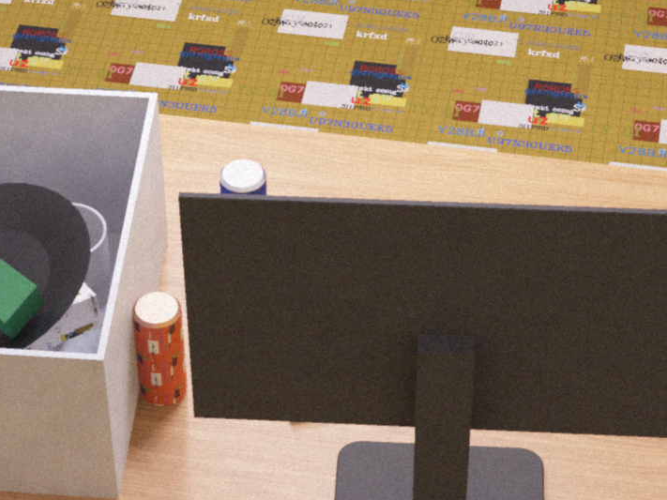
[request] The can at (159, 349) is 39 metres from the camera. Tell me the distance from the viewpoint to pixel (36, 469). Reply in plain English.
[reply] Roughly 2.43 metres from the viewpoint.
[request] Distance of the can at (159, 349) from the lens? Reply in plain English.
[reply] 39 metres can't be right. It looks like about 2.48 metres.
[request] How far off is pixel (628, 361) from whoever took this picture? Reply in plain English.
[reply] Estimated at 2.26 metres.
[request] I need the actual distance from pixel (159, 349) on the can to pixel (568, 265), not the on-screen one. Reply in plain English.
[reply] About 0.52 metres.
